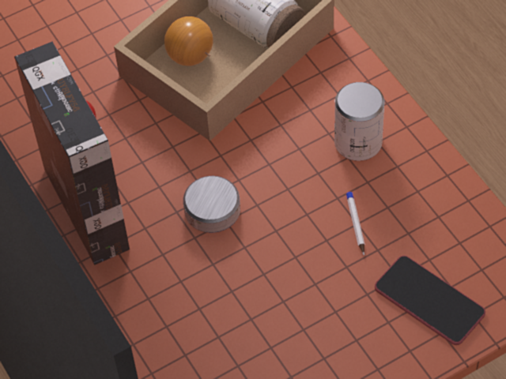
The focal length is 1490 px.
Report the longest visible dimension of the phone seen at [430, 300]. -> 0.15 meters.
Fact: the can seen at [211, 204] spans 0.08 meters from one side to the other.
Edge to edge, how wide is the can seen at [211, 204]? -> Based on your figure, 0.08 meters.
